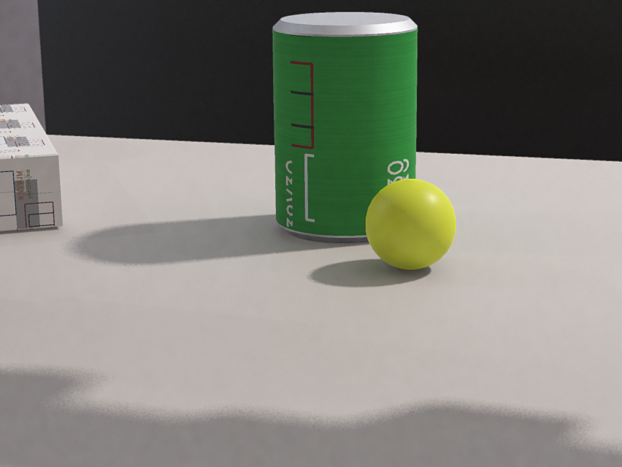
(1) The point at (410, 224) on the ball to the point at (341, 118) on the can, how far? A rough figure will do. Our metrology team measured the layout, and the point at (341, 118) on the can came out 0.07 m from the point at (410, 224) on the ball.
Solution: 0.07 m.
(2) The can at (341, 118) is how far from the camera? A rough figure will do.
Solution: ~0.58 m.
